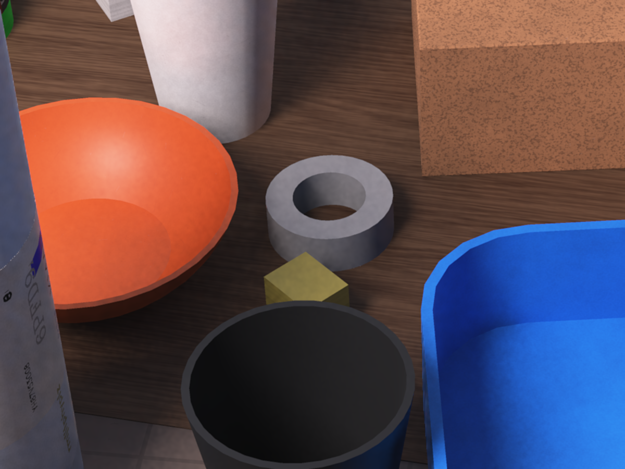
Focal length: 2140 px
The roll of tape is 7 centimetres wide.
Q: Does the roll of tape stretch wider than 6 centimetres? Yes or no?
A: yes
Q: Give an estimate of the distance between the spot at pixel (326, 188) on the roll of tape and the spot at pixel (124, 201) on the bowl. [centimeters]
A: I get 12 centimetres.
